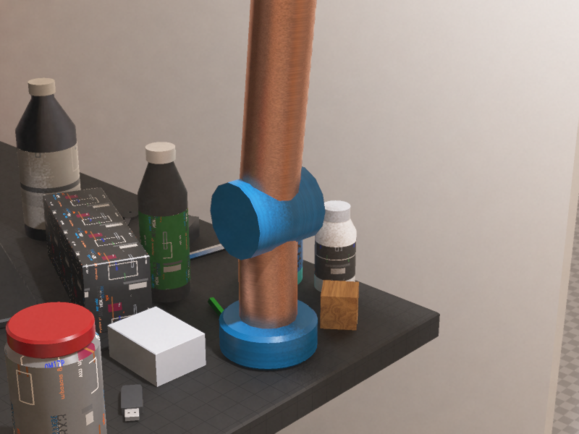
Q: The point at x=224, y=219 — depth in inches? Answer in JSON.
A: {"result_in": 38.1}
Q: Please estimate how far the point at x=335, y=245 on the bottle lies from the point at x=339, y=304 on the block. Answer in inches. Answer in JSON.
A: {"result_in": 3.2}
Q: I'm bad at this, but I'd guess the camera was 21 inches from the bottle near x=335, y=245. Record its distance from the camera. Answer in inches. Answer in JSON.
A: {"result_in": 44}
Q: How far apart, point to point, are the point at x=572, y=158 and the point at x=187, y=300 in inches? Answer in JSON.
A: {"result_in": 18.1}
